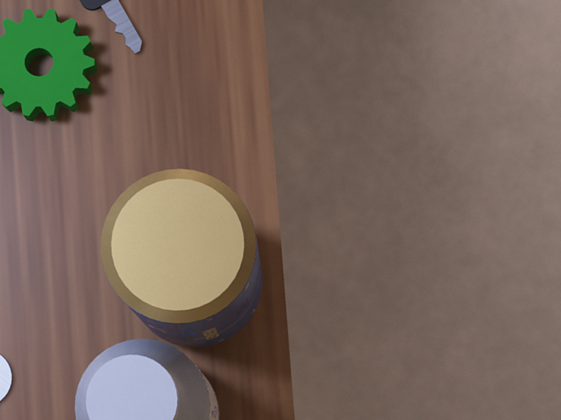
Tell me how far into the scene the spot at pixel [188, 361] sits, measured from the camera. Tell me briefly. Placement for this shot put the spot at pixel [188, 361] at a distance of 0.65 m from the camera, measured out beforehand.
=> The camera is 0.65 m from the spot at pixel [188, 361].
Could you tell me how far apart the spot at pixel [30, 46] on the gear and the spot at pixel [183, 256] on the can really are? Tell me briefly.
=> 0.15 m
